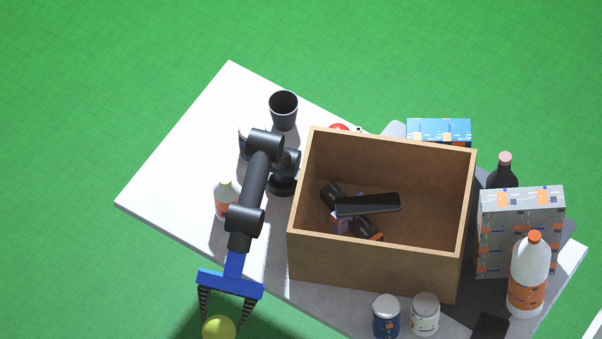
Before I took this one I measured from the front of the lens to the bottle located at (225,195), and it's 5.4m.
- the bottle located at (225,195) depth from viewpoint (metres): 5.4
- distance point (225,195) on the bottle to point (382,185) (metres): 0.5
